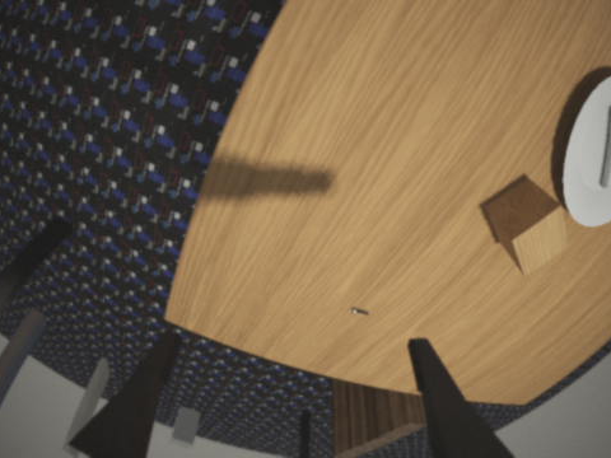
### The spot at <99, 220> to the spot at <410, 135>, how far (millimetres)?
1686 millimeters

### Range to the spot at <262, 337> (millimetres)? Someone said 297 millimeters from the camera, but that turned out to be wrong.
315 millimeters

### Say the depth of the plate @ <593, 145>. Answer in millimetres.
167 millimeters

